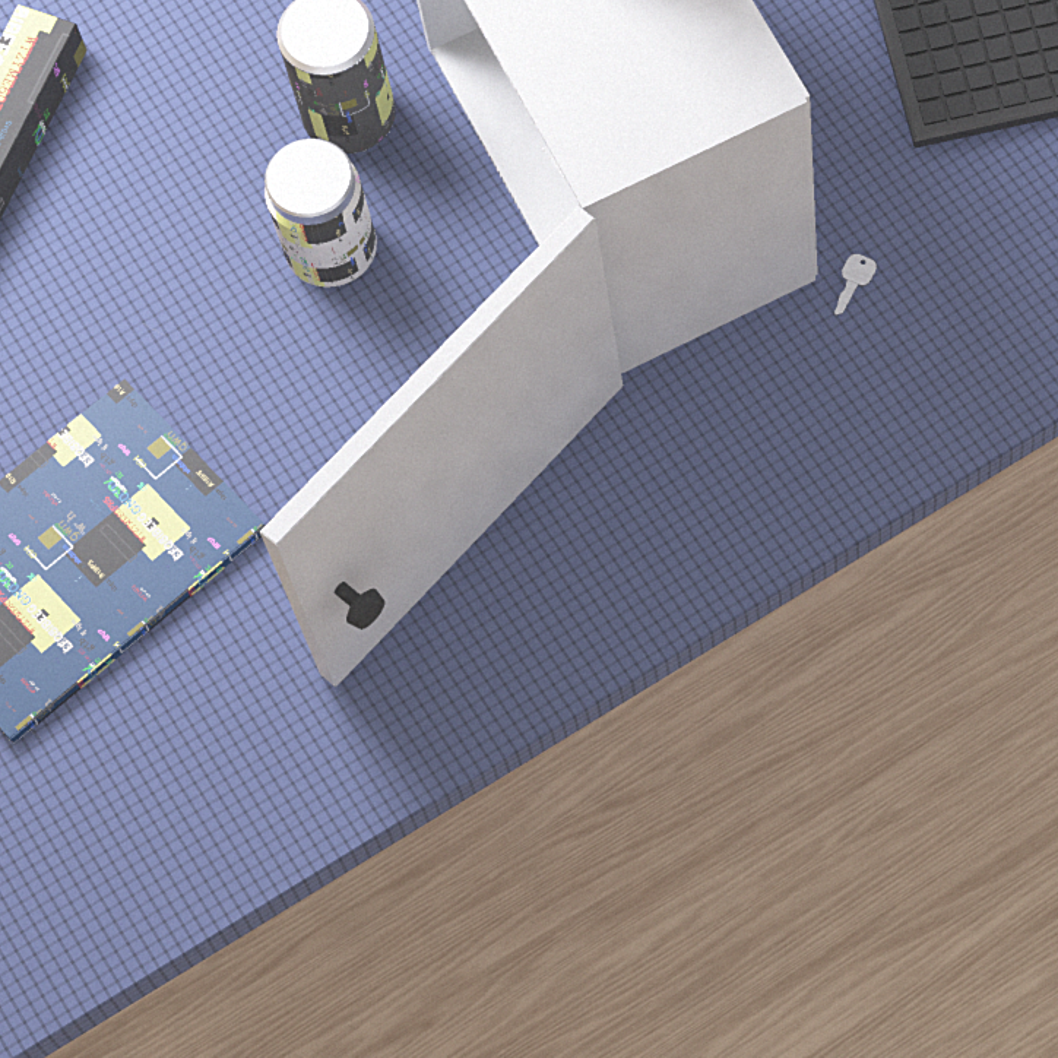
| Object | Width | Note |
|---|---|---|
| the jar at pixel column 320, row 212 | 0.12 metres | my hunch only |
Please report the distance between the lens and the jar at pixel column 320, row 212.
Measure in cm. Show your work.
Actual size ≈ 6.3 cm
Edge pixels: (275, 227), (365, 197)
Apparent size = √((365 − 275)² + (227 − 197)²) = 95 px
Focal length ≈ 3660 px
Depth = focal length × actual size / apparent size = 3660 × 6.3 / 95 = 242.7 cm
